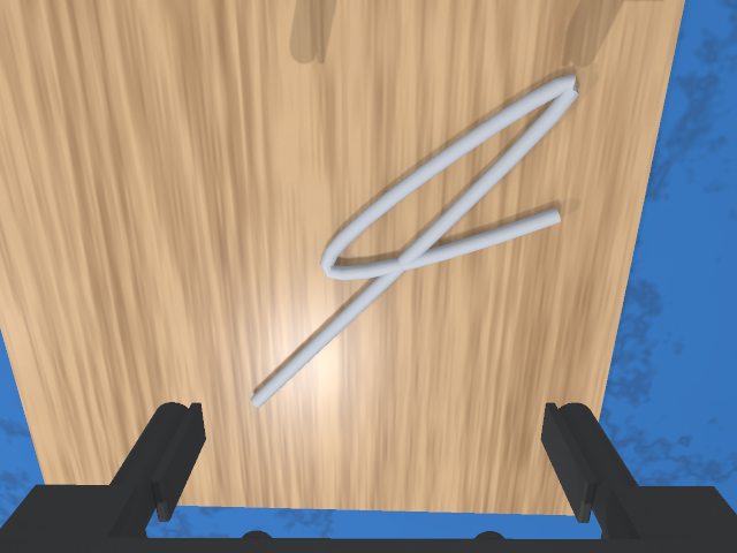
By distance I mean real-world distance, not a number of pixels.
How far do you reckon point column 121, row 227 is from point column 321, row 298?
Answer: approximately 0.098m
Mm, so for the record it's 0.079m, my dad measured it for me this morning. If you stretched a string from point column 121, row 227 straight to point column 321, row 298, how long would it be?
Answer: 0.079m
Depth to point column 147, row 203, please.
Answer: approximately 0.195m
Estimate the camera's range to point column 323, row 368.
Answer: approximately 0.22m
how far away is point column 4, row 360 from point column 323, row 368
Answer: approximately 0.134m
